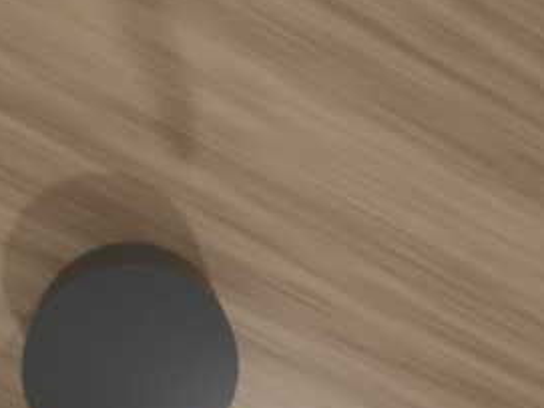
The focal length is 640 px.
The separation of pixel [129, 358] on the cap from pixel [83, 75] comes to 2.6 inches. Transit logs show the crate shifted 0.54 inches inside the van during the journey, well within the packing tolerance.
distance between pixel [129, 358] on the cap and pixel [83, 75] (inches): 2.6
